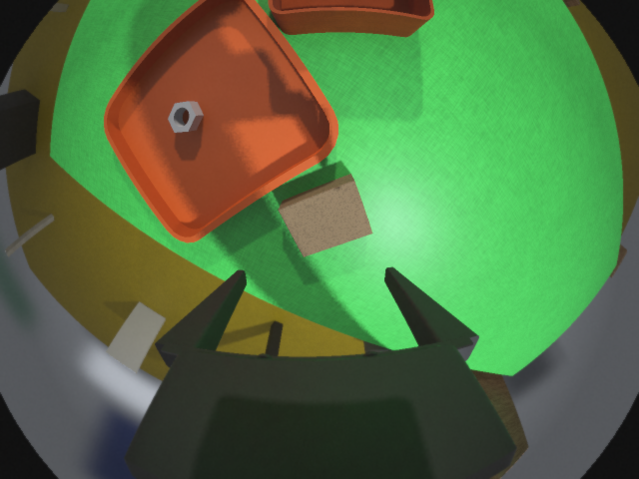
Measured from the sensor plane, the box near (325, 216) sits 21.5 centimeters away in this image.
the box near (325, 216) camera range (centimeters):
21.5
